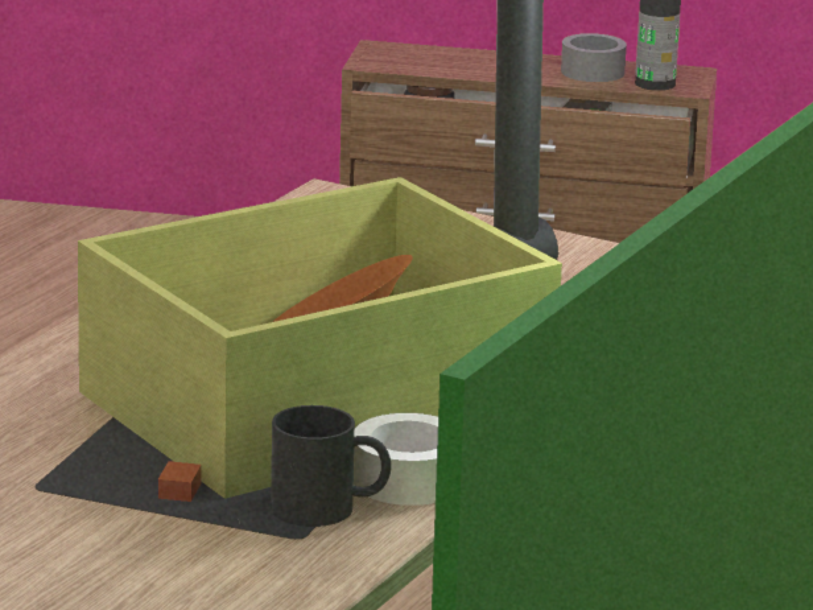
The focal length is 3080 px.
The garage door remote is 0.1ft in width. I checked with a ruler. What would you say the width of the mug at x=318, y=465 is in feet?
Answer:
0.4
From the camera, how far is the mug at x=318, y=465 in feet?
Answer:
9.6
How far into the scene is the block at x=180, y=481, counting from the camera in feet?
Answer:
9.8
